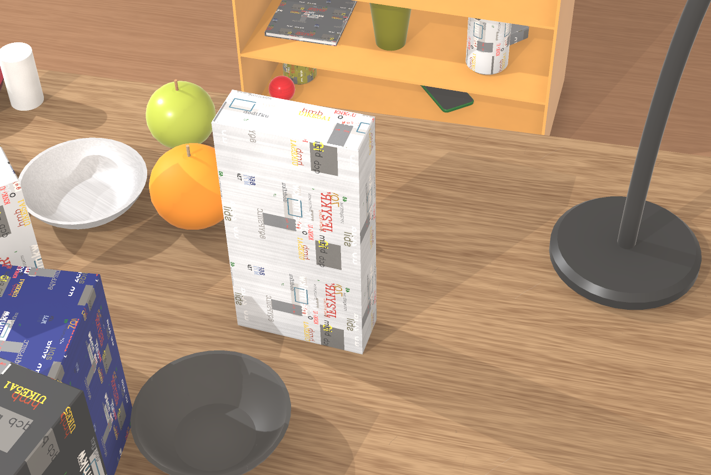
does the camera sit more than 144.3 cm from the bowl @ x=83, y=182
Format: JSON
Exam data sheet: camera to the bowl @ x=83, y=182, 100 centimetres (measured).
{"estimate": false}
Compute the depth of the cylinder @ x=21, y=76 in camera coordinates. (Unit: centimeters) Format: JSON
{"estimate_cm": 105.1}
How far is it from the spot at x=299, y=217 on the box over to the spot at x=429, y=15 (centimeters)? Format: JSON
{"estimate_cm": 168.1}
